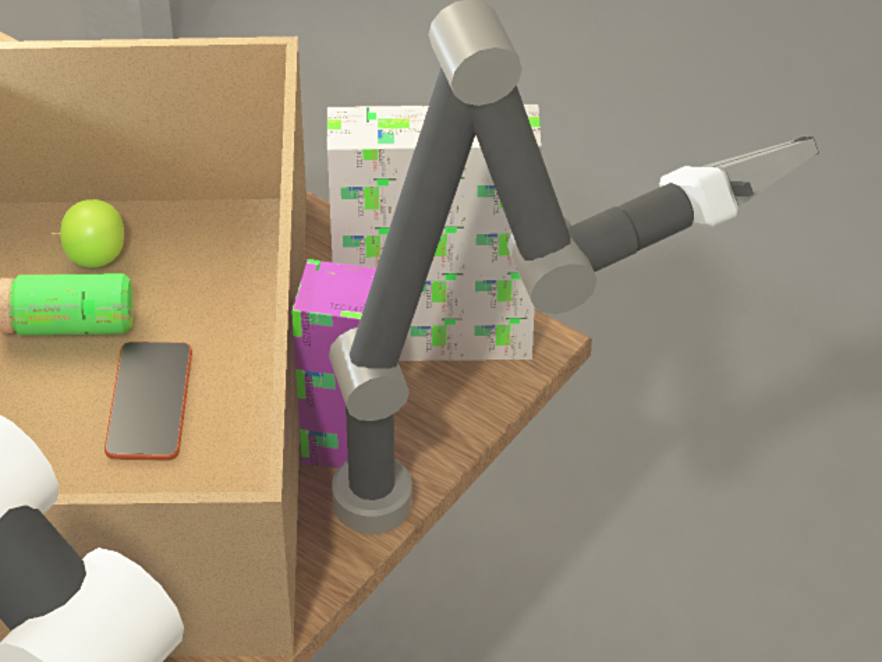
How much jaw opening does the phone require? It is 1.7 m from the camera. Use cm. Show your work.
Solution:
Depth = 170.0 cm, as given
Edges: (114, 396), (184, 405)
Size in the image = sqrt((184 - 114)**2 + (405 - 396)**2) = 71 px
Focal length ~ 2200 px
Actual size = depth * size in the image / focal length = 170.0 * 71 / 2200 = 5.5 cm
